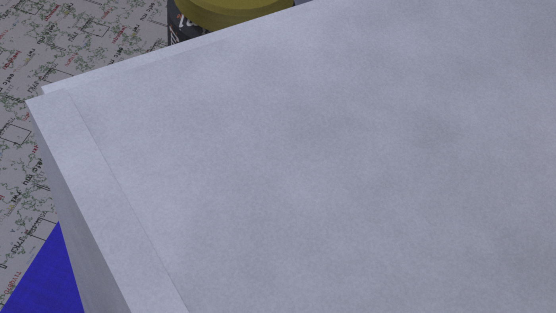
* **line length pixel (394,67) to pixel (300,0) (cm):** 18.7
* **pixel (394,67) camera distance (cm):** 20.3
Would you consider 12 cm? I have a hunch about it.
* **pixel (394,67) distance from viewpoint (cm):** 20.3
